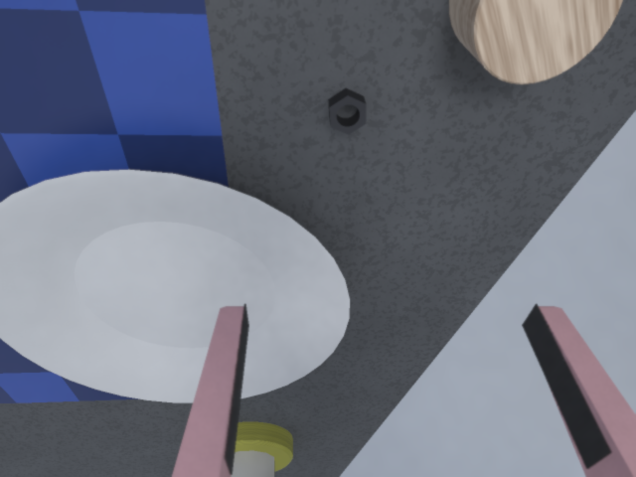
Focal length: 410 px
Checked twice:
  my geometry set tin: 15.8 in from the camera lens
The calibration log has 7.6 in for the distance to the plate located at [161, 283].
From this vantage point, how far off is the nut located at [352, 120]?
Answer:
5.6 in
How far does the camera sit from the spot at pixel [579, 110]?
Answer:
5.8 in
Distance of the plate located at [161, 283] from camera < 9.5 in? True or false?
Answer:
true
